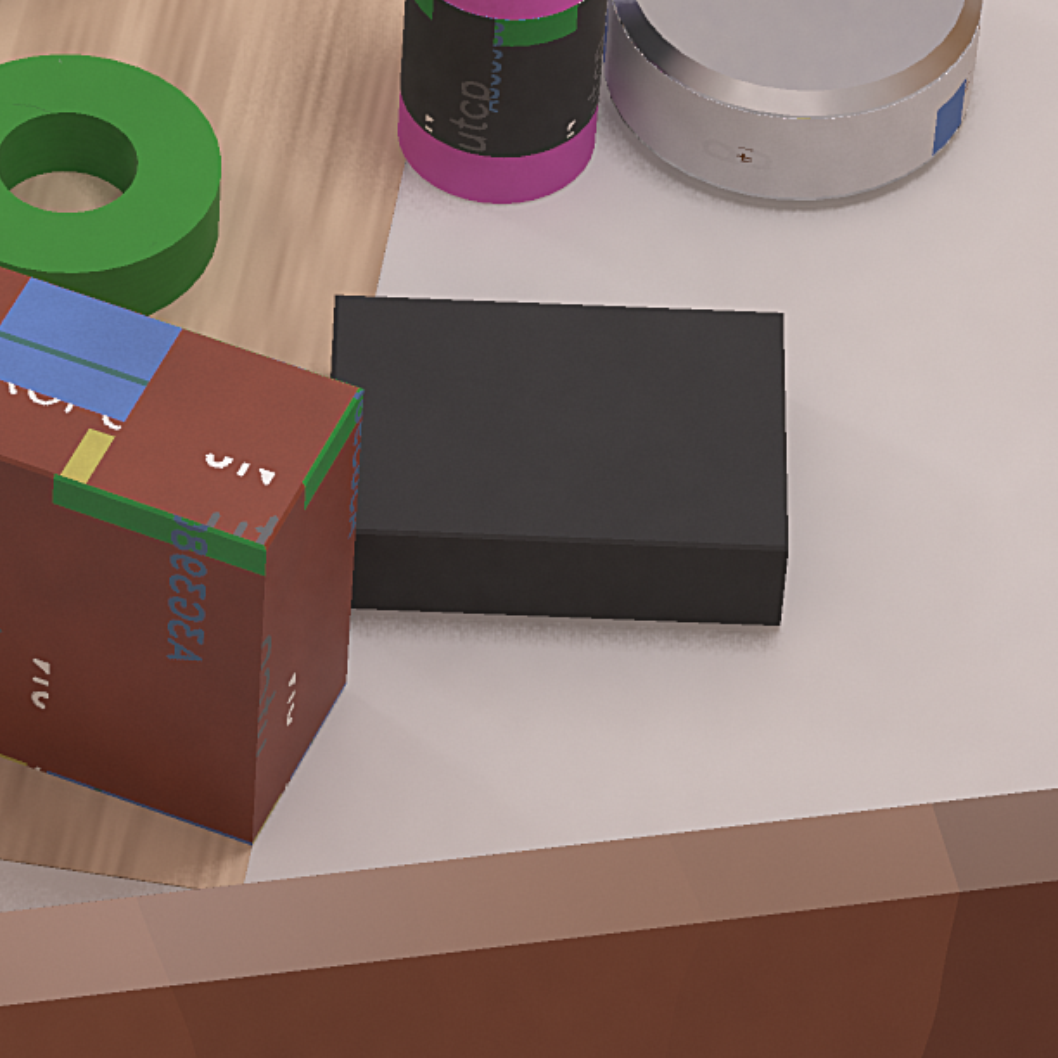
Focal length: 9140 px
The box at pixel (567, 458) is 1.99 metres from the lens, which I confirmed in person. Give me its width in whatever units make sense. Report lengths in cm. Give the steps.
Depth = 199.0 cm, as given
Opposite edges: (360, 452), (785, 469)
Span in the image = sqrt((785 - 360)**2 + (469 - 452)**2) = 425 px
True span = depth * span in the image / focal length = 199.0 * 425 / 9140 = 9.3 cm
